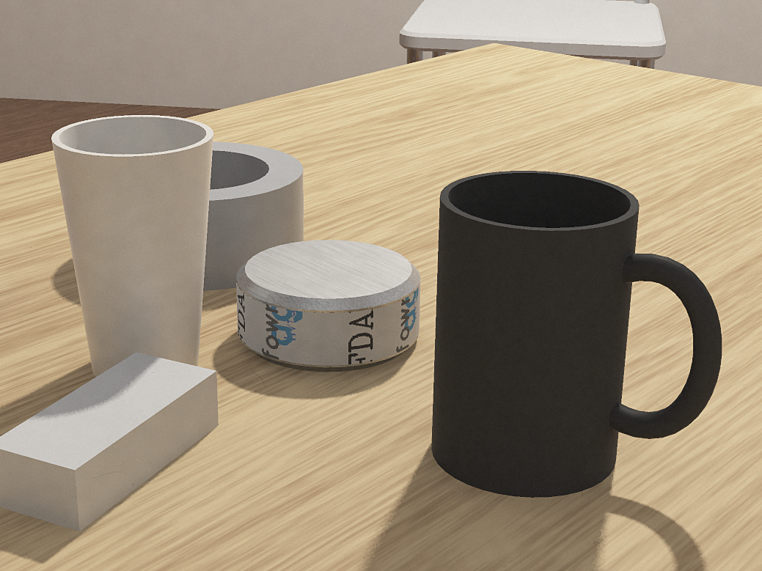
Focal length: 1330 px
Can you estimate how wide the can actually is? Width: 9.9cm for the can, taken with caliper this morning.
No need to estimate: it's 9.9cm.
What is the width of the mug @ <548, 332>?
12.3cm
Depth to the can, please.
69.4cm from the camera.
